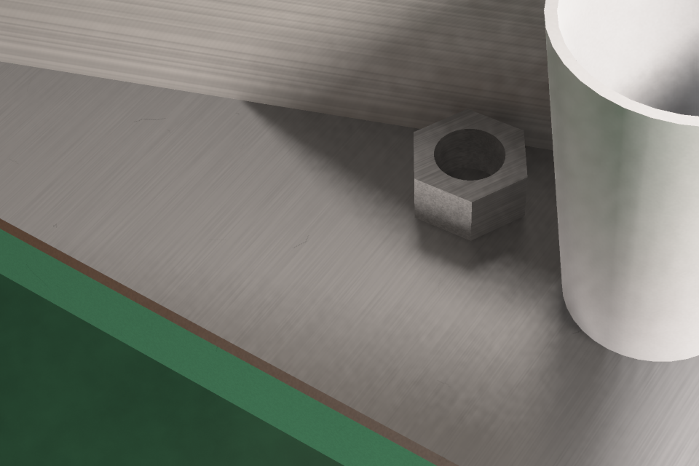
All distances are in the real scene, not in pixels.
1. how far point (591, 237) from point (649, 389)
5.1 centimeters
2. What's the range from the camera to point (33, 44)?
48.2 centimeters
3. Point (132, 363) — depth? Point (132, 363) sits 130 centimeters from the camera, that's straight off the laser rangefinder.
130 centimeters
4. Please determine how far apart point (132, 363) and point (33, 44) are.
80.3 centimeters
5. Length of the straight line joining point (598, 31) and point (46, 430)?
93.3 centimeters
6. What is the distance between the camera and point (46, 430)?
125.8 centimeters
